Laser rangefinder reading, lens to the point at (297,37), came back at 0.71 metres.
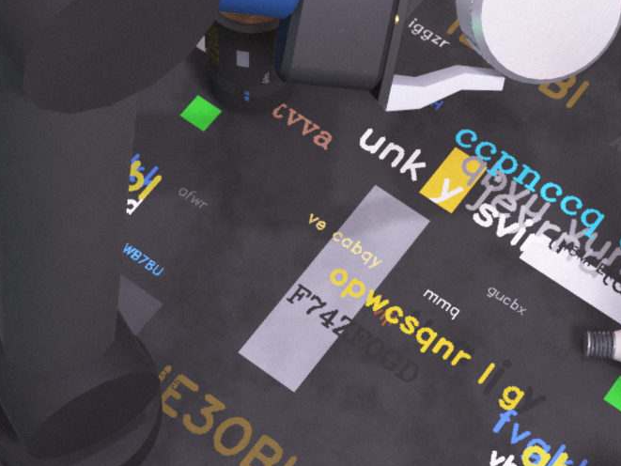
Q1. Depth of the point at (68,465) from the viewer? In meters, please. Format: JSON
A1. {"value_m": 0.82}

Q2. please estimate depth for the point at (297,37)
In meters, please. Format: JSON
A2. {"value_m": 0.71}

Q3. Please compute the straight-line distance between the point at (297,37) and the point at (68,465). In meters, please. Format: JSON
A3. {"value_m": 0.26}

